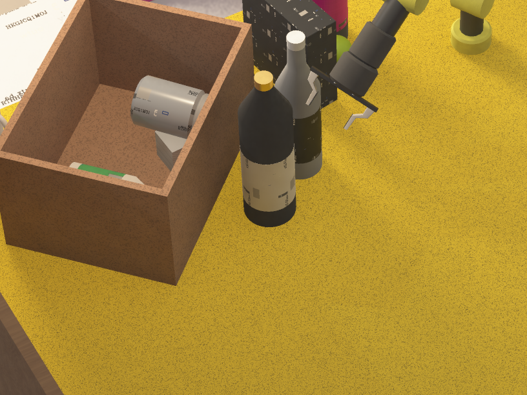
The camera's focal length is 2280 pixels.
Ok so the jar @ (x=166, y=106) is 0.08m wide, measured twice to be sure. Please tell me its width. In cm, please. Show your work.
Real span ≈ 8.0 cm (from the question)
There's nothing to calculate: the width is 8.0 cm.
